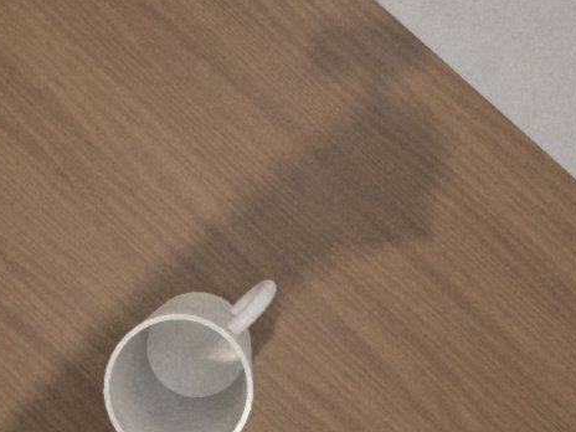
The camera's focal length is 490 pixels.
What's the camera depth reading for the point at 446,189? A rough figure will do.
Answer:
About 39 cm.
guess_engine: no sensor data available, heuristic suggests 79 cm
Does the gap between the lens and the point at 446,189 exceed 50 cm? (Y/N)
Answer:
N.
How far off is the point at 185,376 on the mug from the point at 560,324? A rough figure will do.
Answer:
Straight line: 29 cm.
